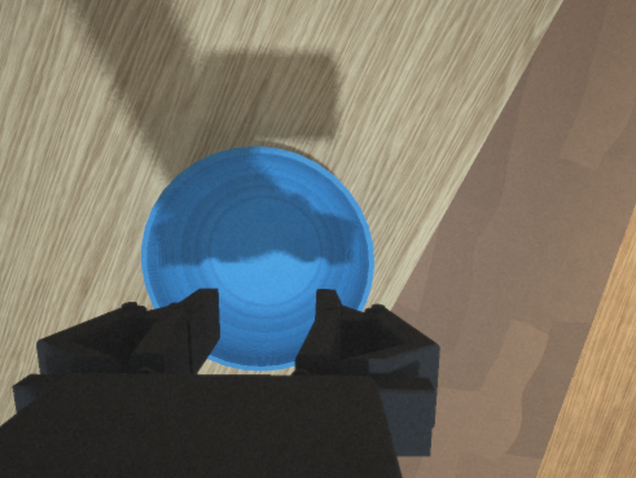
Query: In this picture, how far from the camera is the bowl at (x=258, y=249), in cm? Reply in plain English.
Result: The scene depth at the bowl at (x=258, y=249) is 22.9 cm.
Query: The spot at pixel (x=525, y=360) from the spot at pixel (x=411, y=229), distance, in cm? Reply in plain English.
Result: Measured in 3D, the distance from the spot at pixel (x=525, y=360) to the spot at pixel (x=411, y=229) is 12.5 cm.
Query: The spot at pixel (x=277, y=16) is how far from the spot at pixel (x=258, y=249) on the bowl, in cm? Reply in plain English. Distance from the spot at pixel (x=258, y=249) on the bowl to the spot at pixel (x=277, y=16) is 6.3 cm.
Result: The segment joining the spot at pixel (x=258, y=249) on the bowl and the spot at pixel (x=277, y=16) has a length of 6.3 cm.
